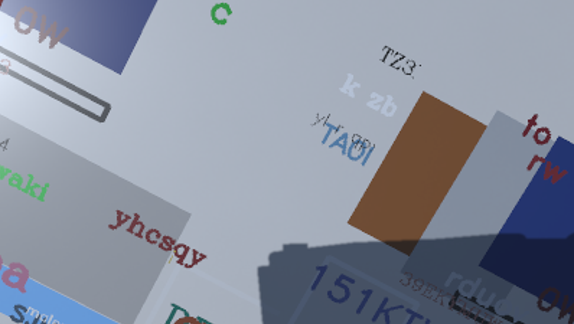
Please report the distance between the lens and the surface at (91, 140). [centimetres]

Approx. 16.3 cm.

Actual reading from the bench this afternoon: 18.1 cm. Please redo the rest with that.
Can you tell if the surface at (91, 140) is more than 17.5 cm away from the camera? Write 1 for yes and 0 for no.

1

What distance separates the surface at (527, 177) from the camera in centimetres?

Approx. 17.3 cm.

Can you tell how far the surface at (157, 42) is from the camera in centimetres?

Approx. 17.3 cm.

